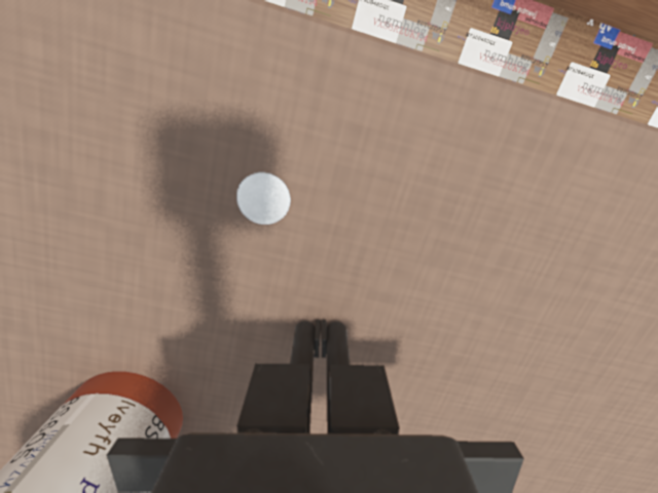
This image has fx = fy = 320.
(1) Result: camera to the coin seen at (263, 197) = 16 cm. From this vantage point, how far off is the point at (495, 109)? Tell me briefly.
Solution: 15.1 cm.
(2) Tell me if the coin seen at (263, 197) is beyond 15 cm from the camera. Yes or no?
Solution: yes
